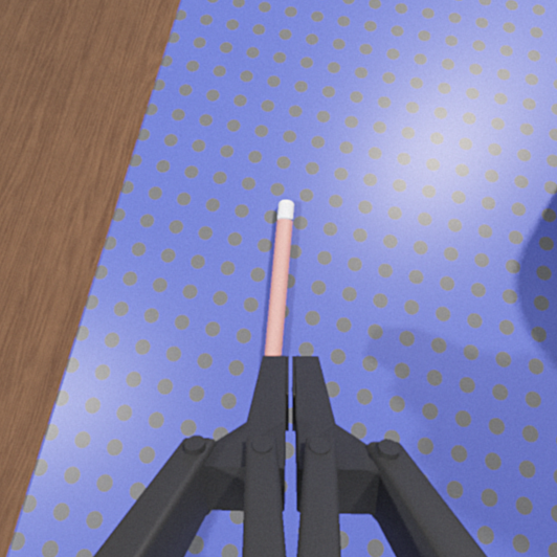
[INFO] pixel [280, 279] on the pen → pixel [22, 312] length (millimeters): 862
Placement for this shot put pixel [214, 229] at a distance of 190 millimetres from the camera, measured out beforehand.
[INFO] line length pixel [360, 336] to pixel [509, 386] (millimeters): 75
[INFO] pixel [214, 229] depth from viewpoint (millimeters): 190
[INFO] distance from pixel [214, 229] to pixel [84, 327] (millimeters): 81
